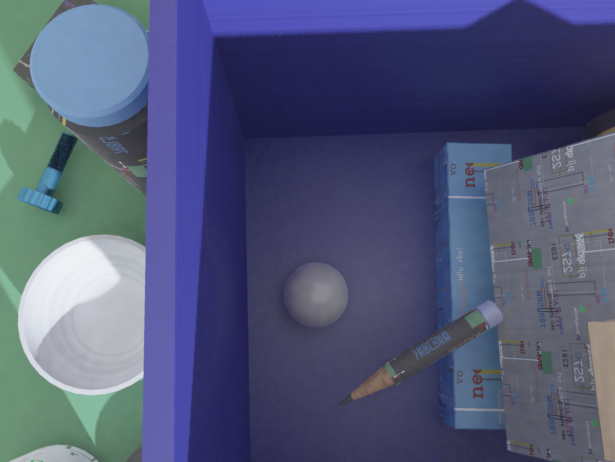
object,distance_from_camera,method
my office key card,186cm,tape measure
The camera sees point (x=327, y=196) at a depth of 39cm.
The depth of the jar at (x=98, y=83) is 25cm.
